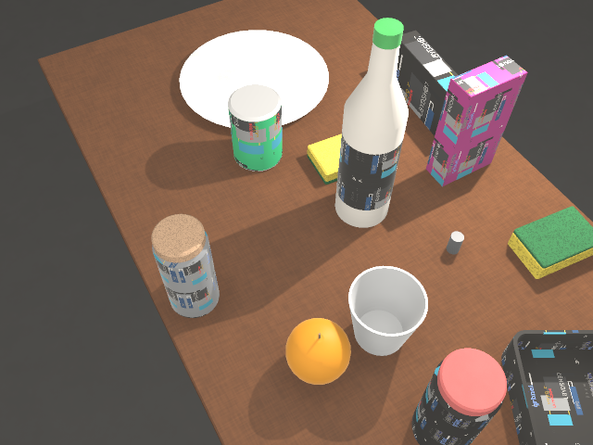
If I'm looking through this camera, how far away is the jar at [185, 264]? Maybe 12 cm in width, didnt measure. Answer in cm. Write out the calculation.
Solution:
True span: about 5.8 cm
Edges: (160, 272), (212, 259)
Span in pixels = sqrt((212 - 160)^2 + (272 - 259)^2) = 54 px
Focal length: about 590 px
Distance = focal length * true span / span in pixels = 590 * 5.8 / 54 = 63.4 cm
